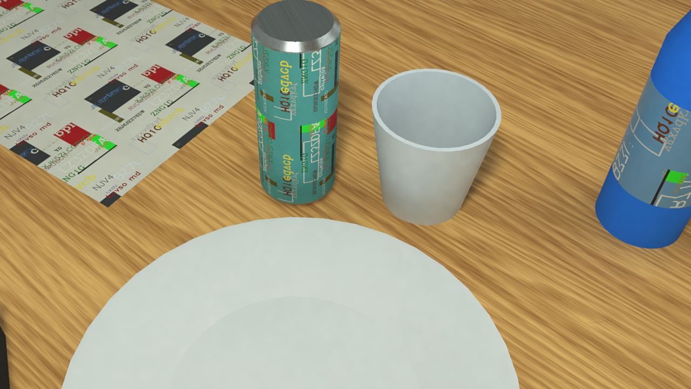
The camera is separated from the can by 43 cm.
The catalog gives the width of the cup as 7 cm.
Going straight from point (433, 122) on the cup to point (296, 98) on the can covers 11 cm.
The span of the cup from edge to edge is 7 cm.
